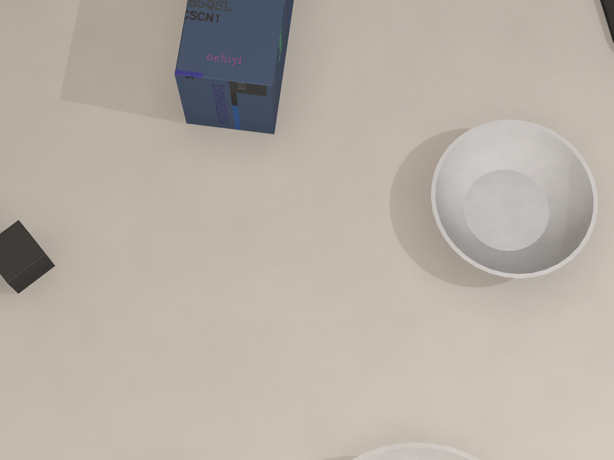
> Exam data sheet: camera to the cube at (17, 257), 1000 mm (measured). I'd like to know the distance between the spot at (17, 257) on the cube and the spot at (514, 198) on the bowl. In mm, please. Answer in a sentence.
Between the spot at (17, 257) on the cube and the spot at (514, 198) on the bowl, the distance is 470 mm.
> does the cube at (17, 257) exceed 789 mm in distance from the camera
Yes
